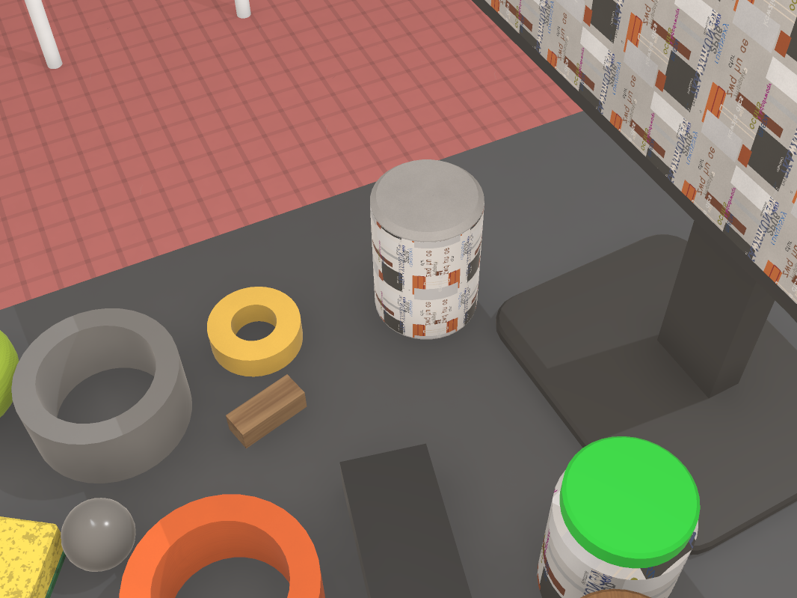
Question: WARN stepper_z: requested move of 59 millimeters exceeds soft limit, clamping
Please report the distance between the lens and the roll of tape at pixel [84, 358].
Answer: approx. 680 millimeters

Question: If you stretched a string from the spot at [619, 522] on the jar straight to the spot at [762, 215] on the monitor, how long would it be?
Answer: approx. 177 millimeters

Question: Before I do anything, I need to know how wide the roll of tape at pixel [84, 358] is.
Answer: approx. 101 millimeters

